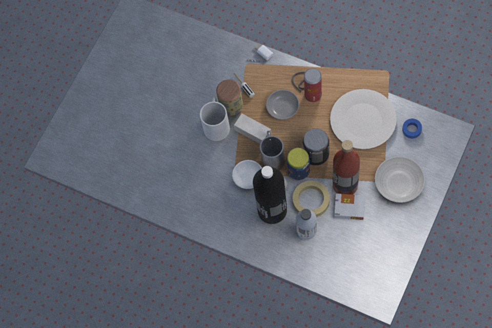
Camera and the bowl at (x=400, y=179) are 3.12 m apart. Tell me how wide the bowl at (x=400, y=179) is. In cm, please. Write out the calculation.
Depth ≈ 312.0 cm (your figure)
Edges: (375, 179), (424, 179)
Span in pixels = 424 - 375 = 49 px
Focal length ≈ 1060 px
True span = depth × span in pixels / focal length = 312.0 × 49 / 1060 = 14.4 cm
